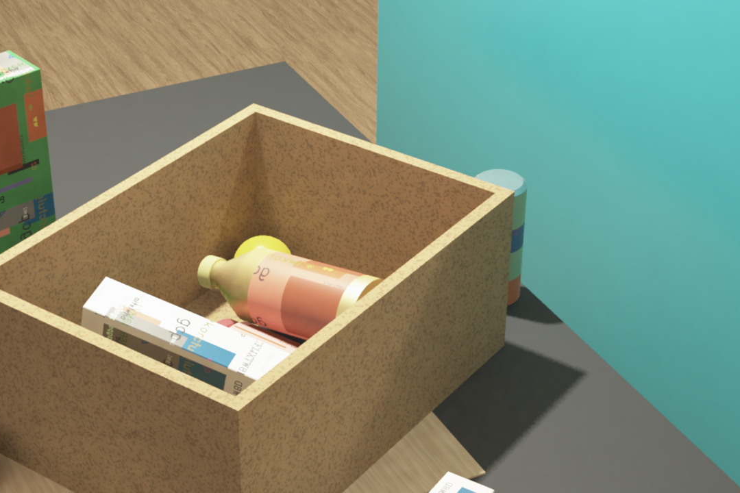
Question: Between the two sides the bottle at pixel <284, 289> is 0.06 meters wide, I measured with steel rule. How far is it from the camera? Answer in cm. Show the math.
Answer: Real size = 6.0 cm, as given
Endpoints: (276, 330), (296, 256)
Apparent size = √((296 - 276)² + (330 - 256)²) = 77 px
Focal length ≈ 1650 px
Depth = focal length × real size / apparent size = 1650 × 6.0 / 77 = 128.6 cm
